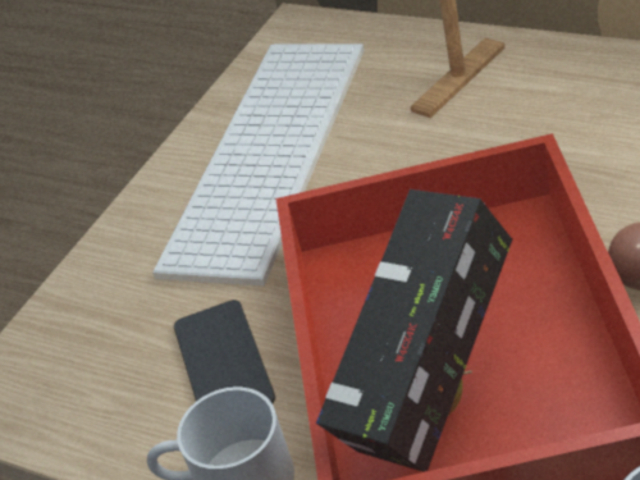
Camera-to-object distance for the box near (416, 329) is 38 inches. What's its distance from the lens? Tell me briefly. 38 inches.
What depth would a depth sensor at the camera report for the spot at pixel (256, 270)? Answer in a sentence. The camera is 49.7 inches from the spot at pixel (256, 270).
